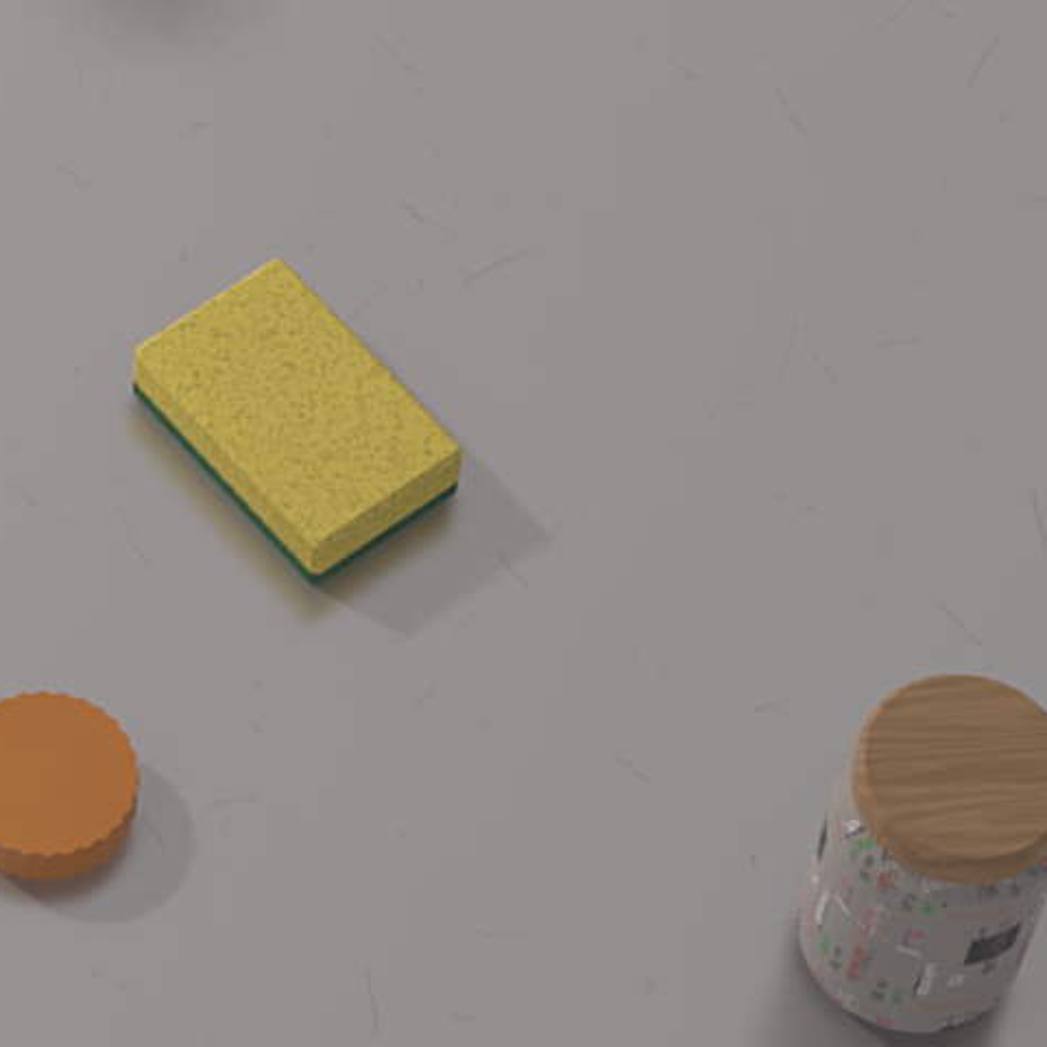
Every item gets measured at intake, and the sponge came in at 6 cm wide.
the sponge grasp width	6 cm
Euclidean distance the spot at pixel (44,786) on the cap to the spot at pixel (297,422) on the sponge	14 cm
